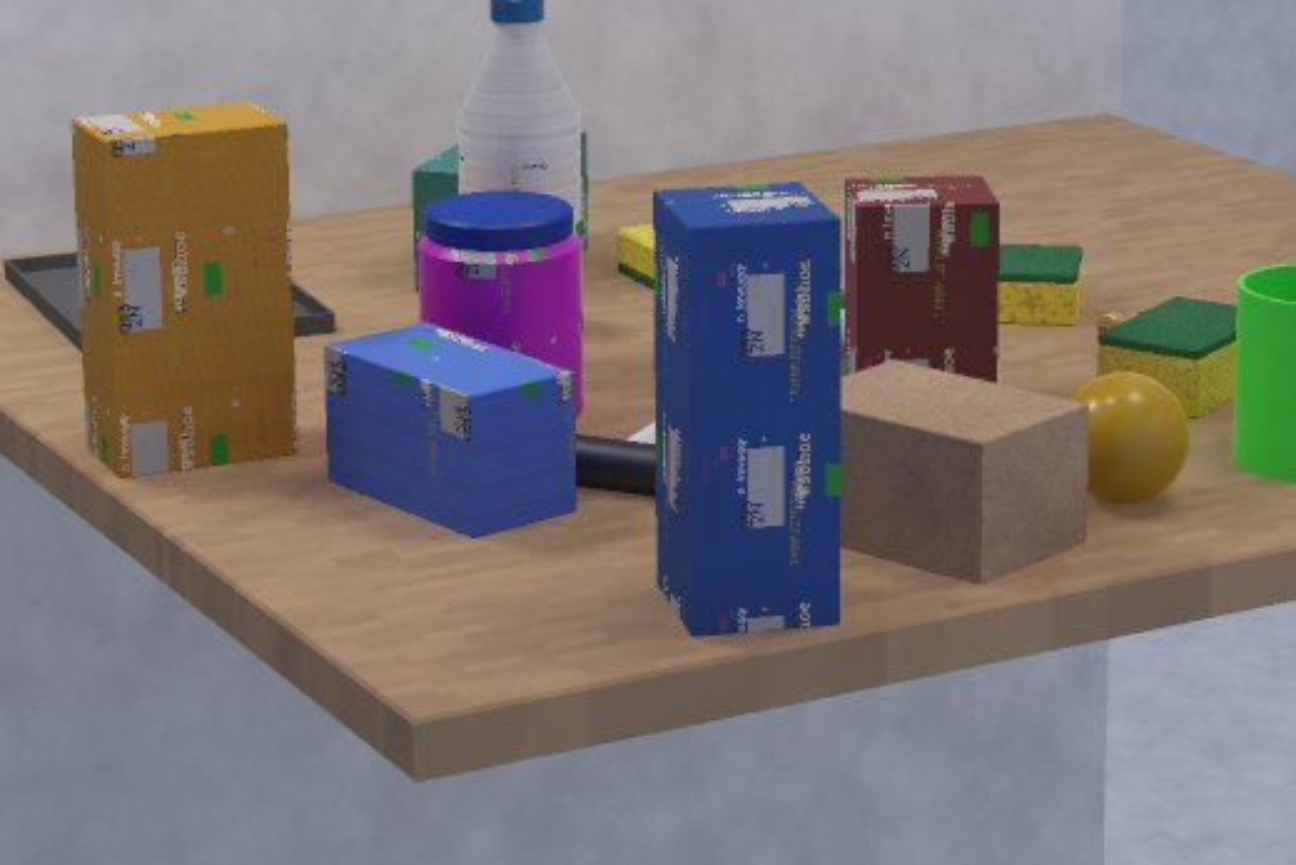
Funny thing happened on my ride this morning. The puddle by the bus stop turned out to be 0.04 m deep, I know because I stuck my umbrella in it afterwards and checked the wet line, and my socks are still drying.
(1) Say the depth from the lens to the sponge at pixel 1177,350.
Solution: Estimated at 2.1 m.
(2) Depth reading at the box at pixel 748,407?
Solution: Approximately 1.76 m.
